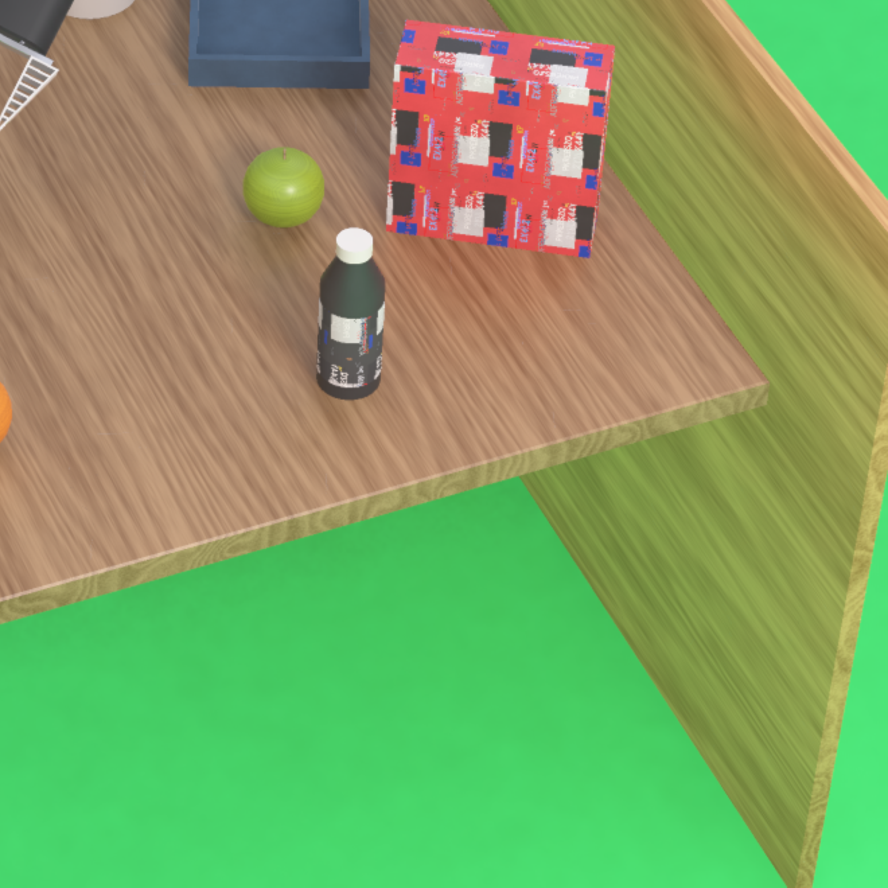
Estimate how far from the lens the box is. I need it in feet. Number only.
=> 10.9
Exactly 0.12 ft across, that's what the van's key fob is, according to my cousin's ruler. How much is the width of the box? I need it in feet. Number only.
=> 0.6
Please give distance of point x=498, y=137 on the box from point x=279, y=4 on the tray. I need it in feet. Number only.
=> 1.3
